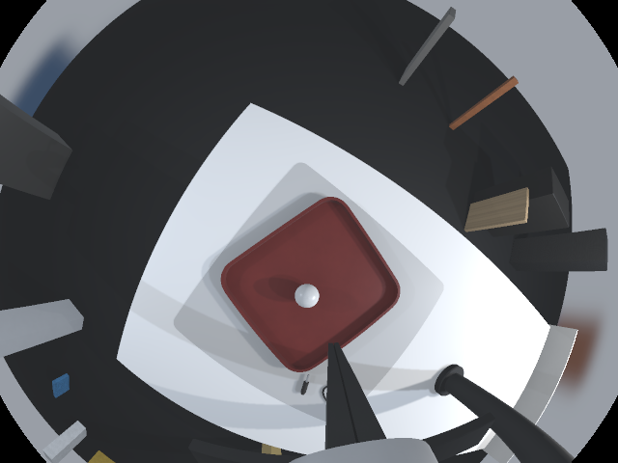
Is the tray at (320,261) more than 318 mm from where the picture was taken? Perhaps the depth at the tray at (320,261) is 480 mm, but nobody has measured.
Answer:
yes
